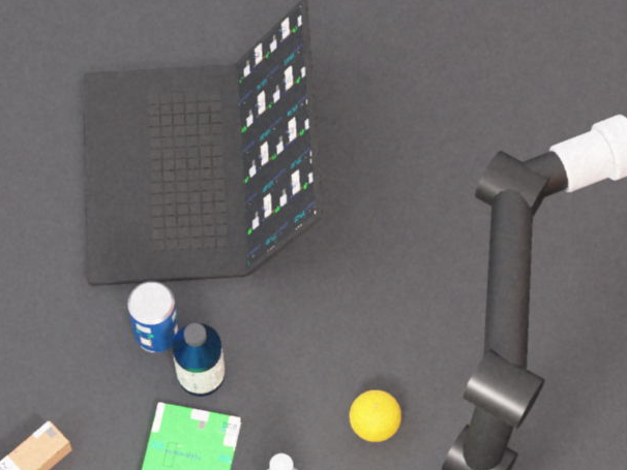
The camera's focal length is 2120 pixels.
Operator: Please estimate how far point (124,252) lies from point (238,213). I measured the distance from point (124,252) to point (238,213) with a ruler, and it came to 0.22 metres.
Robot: 0.22 metres
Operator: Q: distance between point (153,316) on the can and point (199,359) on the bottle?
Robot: approx. 0.12 metres
